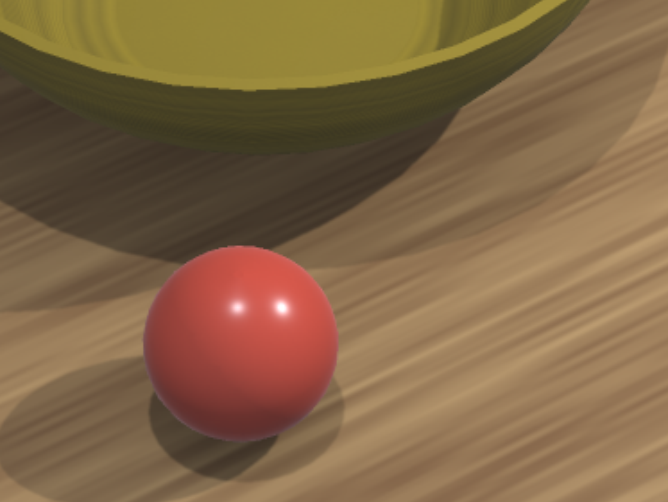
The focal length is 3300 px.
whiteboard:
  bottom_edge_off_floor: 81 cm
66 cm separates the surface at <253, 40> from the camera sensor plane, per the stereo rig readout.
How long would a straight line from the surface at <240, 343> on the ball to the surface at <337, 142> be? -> 6 cm
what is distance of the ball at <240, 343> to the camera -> 56 cm
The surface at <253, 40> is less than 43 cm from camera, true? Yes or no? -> no
